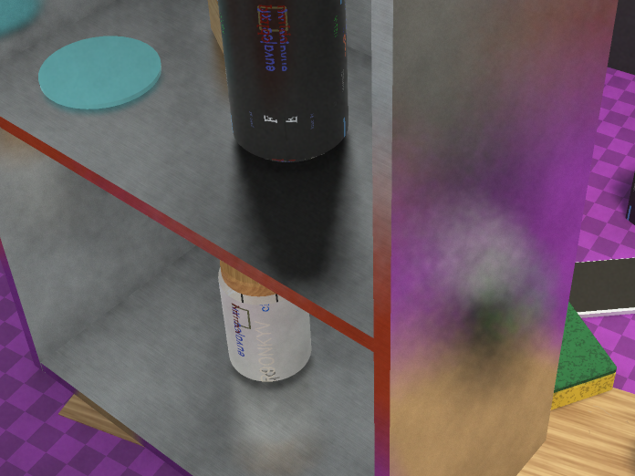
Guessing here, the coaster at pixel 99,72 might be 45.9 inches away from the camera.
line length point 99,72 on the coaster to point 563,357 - 18.7 inches
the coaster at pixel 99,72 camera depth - 32.5 inches
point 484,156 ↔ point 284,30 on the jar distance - 6 inches
